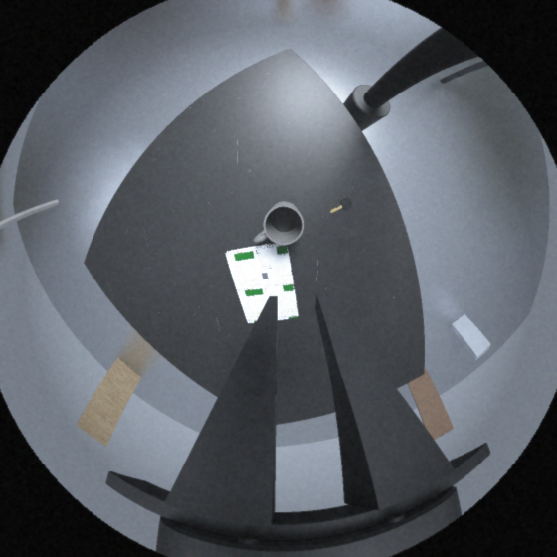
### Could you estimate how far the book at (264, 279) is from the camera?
About 0.439 metres

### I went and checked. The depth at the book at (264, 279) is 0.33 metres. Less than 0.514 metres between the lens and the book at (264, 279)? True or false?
True

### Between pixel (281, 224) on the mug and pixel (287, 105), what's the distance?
About 0.2 metres

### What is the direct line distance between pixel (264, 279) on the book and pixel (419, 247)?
About 0.901 metres

